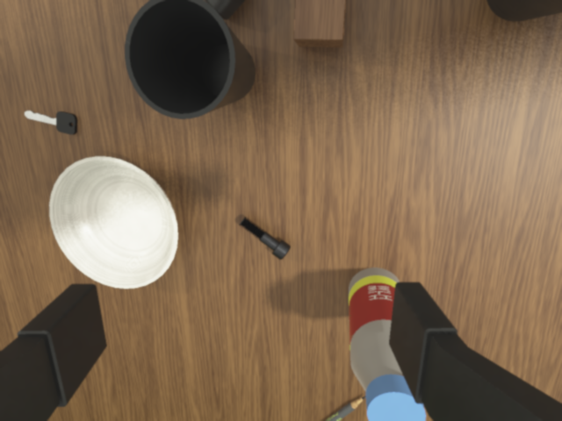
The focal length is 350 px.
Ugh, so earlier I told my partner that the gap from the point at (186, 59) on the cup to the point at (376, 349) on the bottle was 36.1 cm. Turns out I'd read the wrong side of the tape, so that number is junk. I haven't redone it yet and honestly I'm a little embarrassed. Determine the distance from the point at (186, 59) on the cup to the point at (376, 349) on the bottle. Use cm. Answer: Around 23.5 centimetres.
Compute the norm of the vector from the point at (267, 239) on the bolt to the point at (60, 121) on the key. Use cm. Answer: Around 21.2 centimetres.
